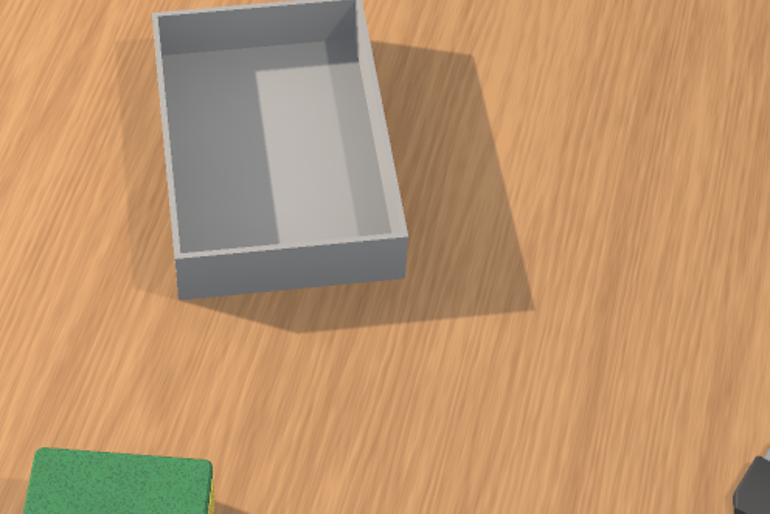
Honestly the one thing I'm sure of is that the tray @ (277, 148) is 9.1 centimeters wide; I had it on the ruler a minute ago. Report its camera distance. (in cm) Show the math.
Physical span = 9.1 cm (from the question)
Edges: (165, 156), (387, 135)
Apparent span = sqrt((387 - 165)^2 + (156 - 135)^2) = 223 px
Focal length ≈ 1810 px
Depth = focal length * physical span / apparent span = 1810 * 9.1 / 223 = 73.9 cm
